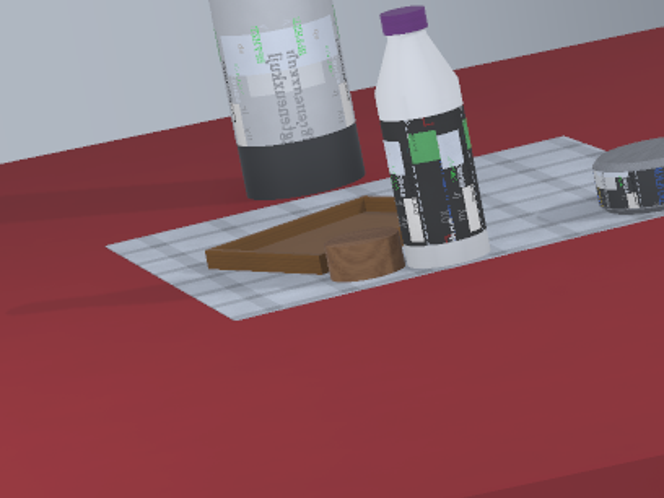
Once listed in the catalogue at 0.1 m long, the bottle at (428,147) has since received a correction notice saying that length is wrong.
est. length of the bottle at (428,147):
0.17 m
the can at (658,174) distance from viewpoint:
3.59 m
